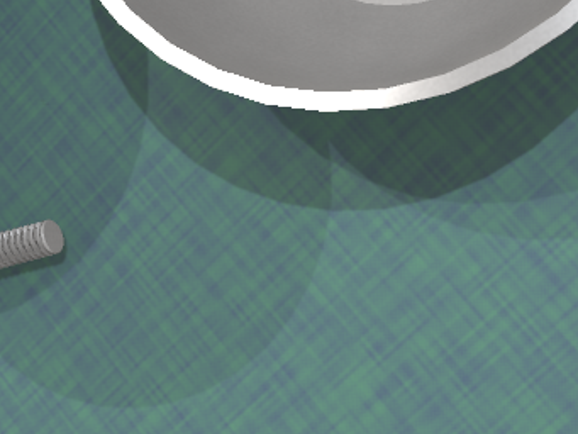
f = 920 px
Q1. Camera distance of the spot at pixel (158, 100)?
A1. 207 mm.

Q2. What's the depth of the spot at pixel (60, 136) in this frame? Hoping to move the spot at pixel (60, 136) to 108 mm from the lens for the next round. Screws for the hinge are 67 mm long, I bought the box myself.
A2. 215 mm.

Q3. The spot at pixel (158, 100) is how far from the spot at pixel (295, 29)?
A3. 41 mm.

